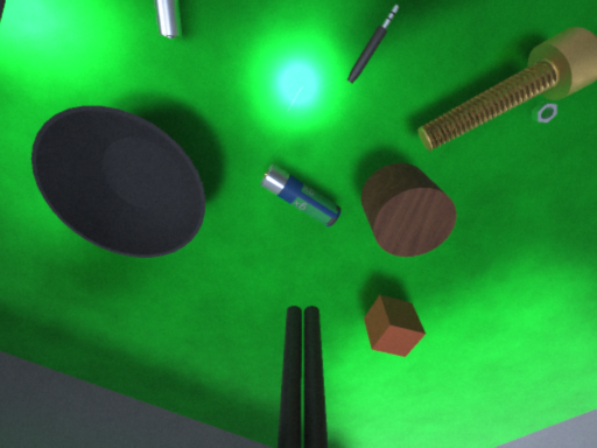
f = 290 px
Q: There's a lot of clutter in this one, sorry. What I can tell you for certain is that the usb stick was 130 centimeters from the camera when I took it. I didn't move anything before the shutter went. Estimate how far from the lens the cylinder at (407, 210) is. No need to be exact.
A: 20 centimeters
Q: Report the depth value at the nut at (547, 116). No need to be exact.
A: 22 centimeters
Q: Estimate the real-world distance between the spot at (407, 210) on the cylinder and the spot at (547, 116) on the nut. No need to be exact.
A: 13 centimeters
